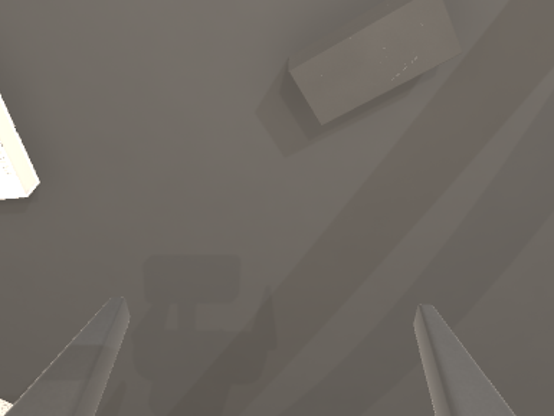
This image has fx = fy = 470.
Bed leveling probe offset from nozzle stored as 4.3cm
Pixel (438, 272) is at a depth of 43cm.
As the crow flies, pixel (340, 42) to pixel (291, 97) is 6.5cm.
